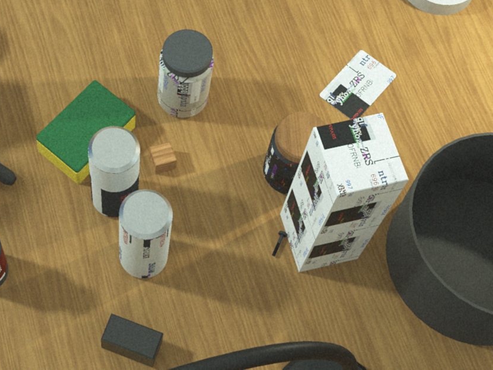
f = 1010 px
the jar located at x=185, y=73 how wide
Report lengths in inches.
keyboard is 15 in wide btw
2.3 in
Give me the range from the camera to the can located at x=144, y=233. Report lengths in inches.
38.7 in
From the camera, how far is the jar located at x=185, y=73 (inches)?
43.1 in
